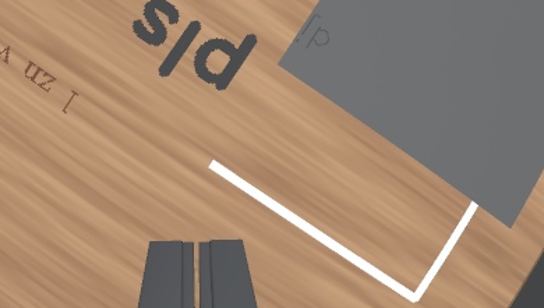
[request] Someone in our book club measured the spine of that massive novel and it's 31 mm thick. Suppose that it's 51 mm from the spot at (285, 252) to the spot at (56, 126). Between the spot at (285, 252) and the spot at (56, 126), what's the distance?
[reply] 51 mm
